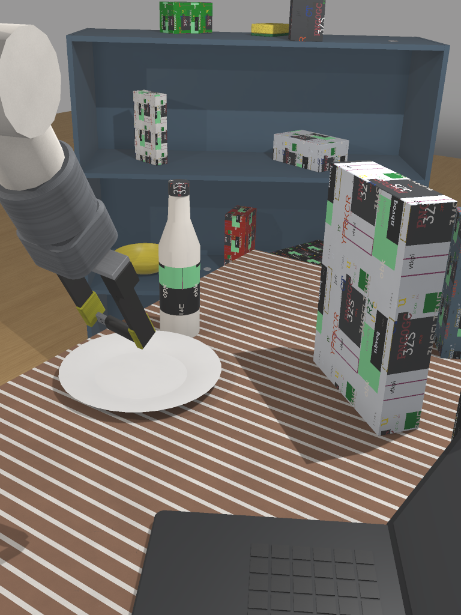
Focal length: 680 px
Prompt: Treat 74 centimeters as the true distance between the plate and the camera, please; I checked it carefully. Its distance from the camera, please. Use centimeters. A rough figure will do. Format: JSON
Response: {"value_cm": 74}

